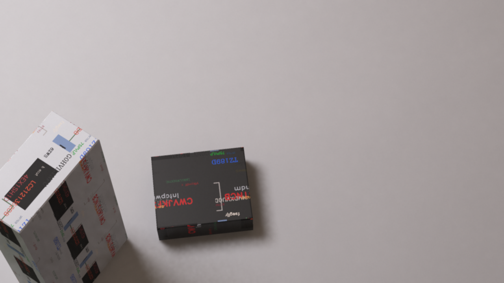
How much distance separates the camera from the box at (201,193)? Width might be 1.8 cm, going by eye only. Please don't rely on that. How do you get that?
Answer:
Actual size ≈ 7.6 cm
Opposite edges: (154, 198), (248, 188)
Size in pixels = √((248 − 154)² + (198 − 188)²) = 95 px
Focal length ≈ 1050 px
Distance = focal length × actual size / size in pixels = 1050 × 7.6 / 95 = 84.0 cm
